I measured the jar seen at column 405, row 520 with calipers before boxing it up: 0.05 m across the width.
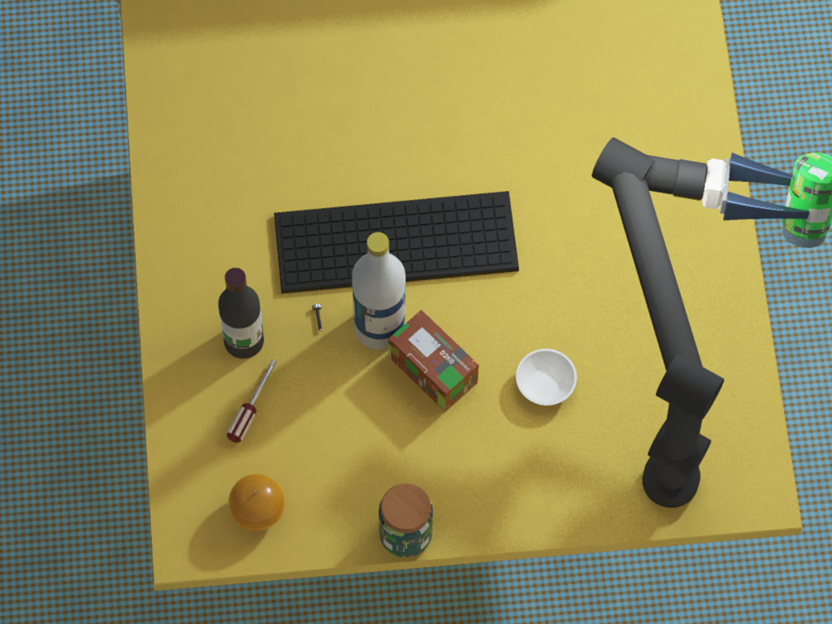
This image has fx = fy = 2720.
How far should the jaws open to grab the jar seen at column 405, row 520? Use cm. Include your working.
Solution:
True span = 5.0 cm (your figure)
There's nothing to calculate: the width is 5.0 cm.
